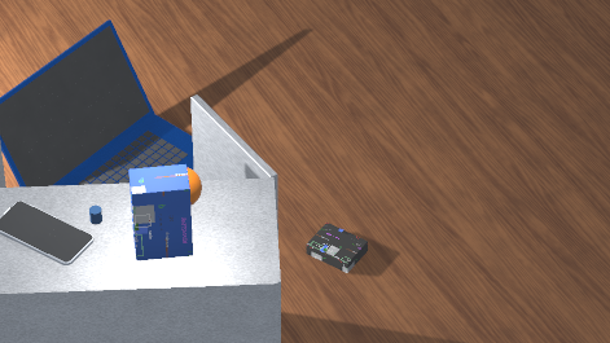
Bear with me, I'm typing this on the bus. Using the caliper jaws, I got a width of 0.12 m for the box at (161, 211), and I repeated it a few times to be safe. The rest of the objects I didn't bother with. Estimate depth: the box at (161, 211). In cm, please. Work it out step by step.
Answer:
Physical size ≈ 12.0 cm (given)
Opposite edges: (133, 214), (191, 210)
Size in the image = √((191 − 133)² + (214 − 210)²) = 58 px
Focal length ≈ 2350 px
Distance from the camera = focal length × physical size / size in the image = 2350 × 12.0 / 58 = 486.2 cm
